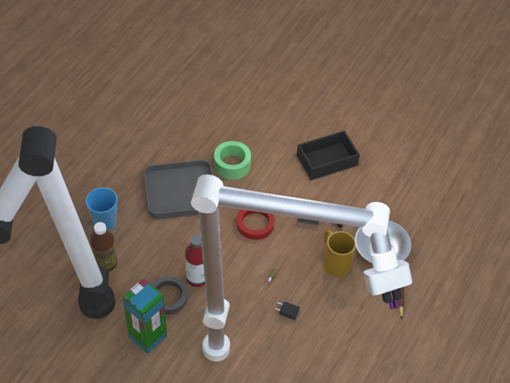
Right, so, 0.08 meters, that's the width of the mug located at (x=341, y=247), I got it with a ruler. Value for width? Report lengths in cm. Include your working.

Actual size ≈ 8.0 cm (as stated)
Answer: 8.0 cm
